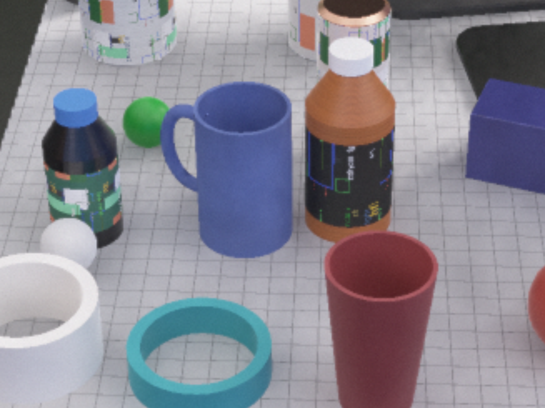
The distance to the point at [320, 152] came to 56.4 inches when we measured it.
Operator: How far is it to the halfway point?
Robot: Going by the figure you gave, it's 28.2 inches.
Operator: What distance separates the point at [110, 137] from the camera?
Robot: That's 56.6 inches.
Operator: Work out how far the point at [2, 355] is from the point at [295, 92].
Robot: Straight line: 20.9 inches.
